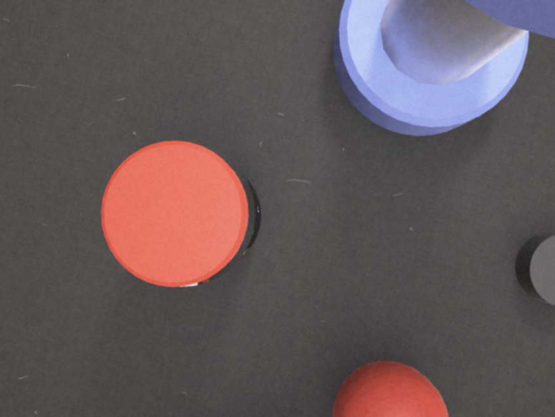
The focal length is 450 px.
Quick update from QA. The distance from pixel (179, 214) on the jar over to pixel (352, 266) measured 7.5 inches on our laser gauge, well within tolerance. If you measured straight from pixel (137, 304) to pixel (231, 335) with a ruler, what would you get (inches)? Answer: 3.5 inches
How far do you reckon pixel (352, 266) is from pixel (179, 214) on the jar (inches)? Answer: 7.5 inches
